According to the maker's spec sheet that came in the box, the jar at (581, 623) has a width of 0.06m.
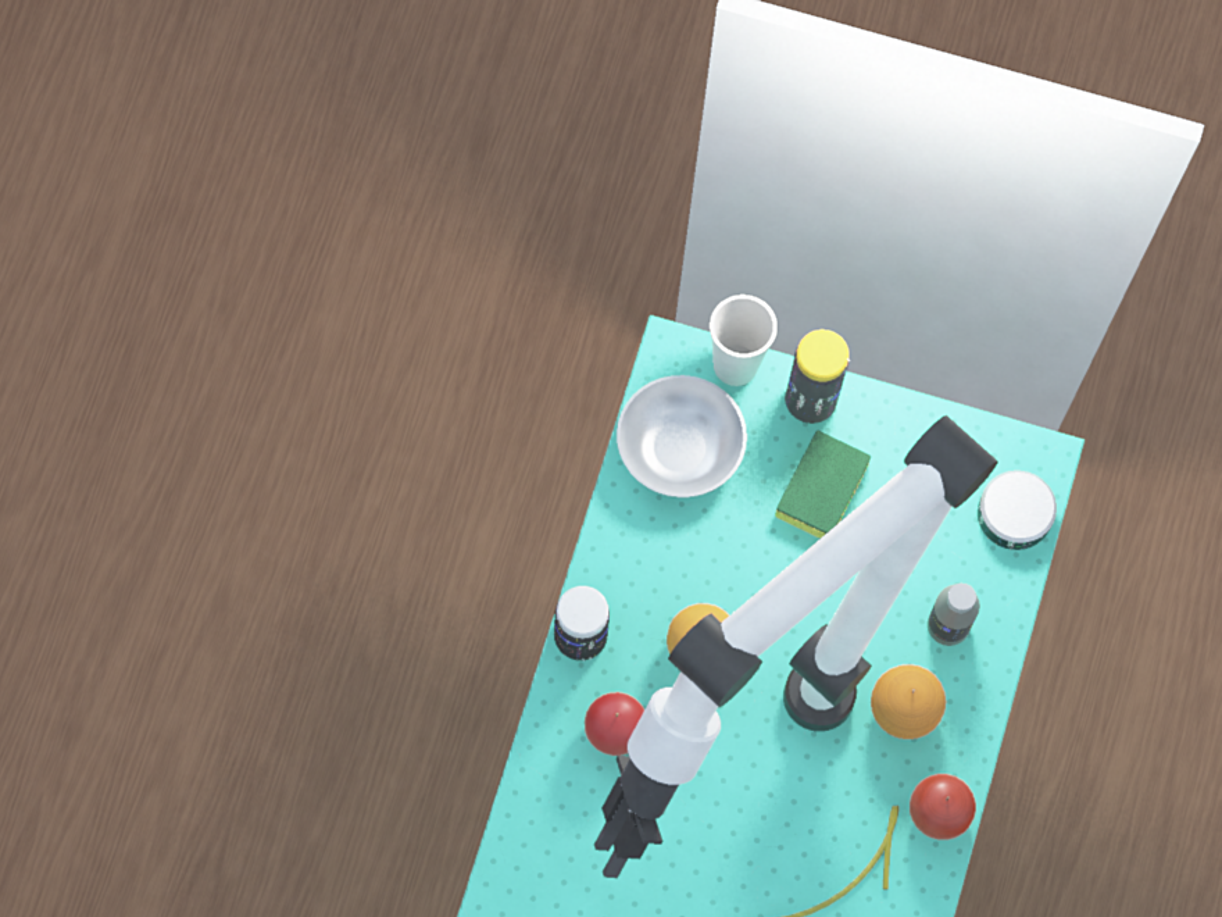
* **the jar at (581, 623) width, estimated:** 0.06m
